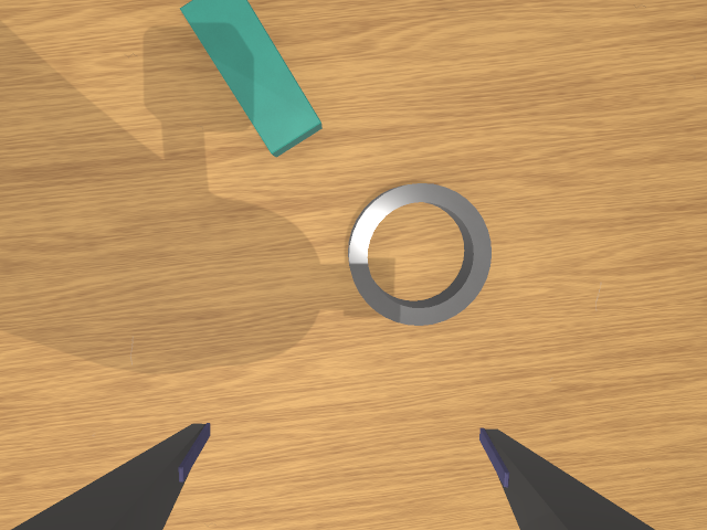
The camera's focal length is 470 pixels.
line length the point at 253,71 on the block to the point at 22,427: 321mm
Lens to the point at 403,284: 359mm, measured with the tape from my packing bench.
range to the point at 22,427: 361mm
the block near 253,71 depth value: 304mm
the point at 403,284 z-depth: 359mm
